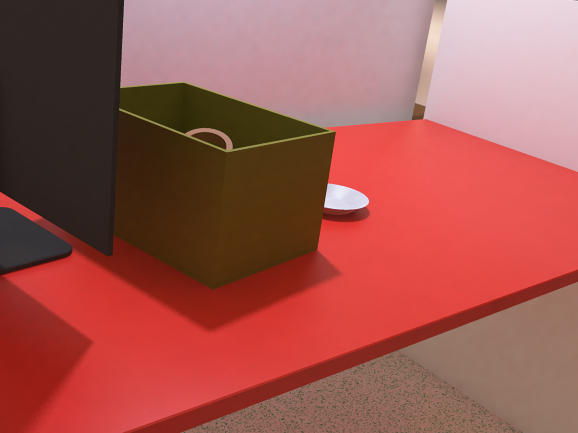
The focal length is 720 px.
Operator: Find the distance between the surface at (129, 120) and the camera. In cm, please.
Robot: It's roughly 114.9 centimetres from the lens.
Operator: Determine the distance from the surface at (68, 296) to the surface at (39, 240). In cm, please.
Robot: I'd say 17.4 centimetres.
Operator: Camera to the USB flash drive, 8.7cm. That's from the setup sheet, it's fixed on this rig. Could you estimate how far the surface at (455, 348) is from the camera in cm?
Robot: It's about 247.2 centimetres away.
